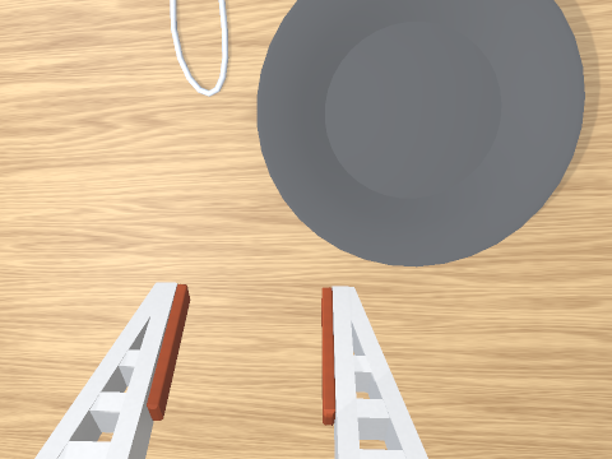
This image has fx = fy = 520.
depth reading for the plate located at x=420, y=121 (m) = 0.317
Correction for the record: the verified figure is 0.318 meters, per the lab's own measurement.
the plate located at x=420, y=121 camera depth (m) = 0.318
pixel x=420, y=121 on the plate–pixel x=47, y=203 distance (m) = 0.268
